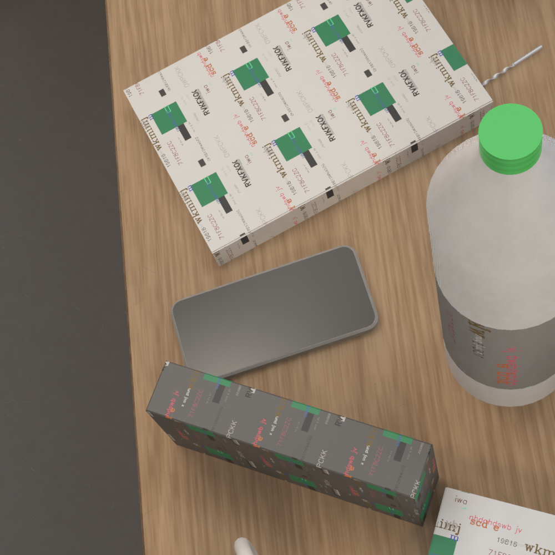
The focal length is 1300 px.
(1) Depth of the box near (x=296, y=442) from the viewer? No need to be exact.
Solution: 32 in
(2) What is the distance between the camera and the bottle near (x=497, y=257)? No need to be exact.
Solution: 26 in
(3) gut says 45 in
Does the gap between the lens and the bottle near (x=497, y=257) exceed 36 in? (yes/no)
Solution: no
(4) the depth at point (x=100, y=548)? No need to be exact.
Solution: 66 in
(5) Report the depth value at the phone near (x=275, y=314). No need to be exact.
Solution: 36 in
